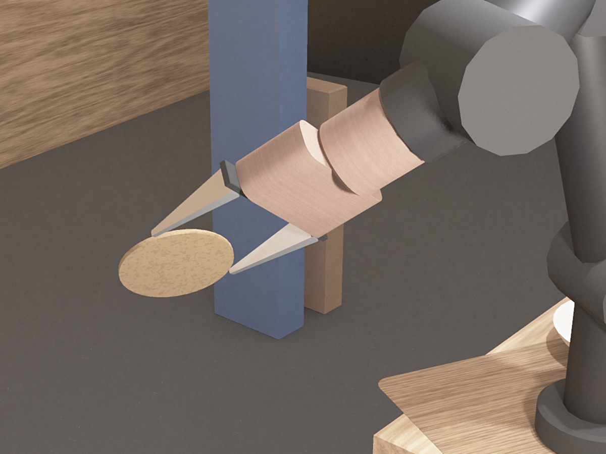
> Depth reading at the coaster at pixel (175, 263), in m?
I'd estimate 0.949m.
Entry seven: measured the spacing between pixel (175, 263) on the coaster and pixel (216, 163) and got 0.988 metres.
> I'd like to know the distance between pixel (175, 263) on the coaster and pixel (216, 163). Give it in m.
It comes to 0.988m.
